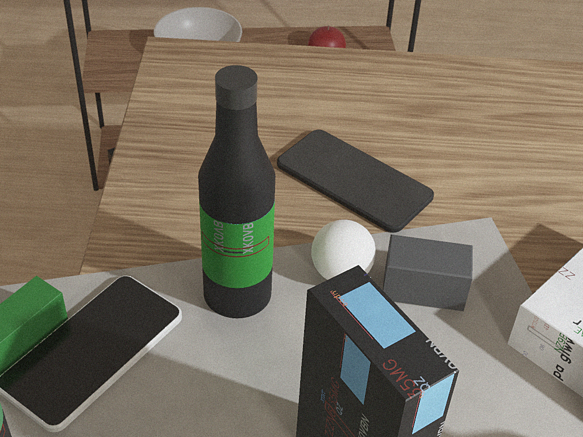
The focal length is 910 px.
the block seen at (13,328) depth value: 71.5 centimeters
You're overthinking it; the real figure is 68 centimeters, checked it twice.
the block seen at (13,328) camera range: 68 centimeters
